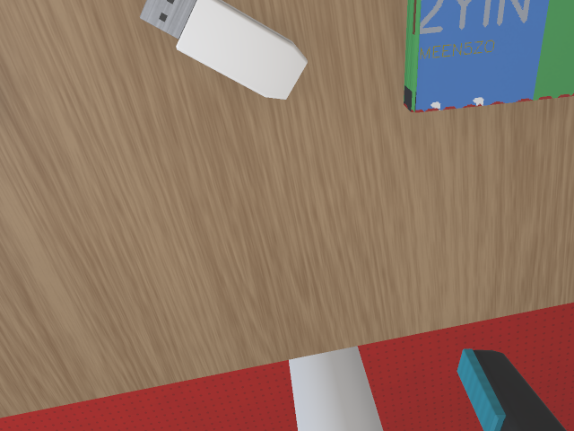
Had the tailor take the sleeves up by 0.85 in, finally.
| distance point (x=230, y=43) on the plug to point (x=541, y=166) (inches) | 4.5 |
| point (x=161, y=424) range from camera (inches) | 58.3 |
